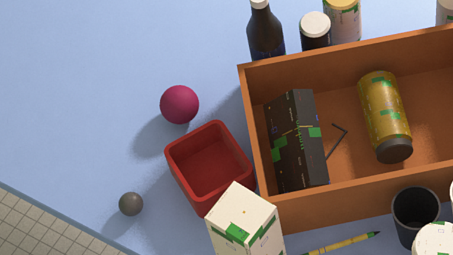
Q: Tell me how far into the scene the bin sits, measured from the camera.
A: 1.87 m.
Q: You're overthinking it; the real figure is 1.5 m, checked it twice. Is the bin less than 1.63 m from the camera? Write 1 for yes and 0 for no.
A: 1
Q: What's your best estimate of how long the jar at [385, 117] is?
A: 0.13 m.
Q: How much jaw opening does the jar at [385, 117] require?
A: 0.05 m.
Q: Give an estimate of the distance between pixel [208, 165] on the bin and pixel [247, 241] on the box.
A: 0.27 m.
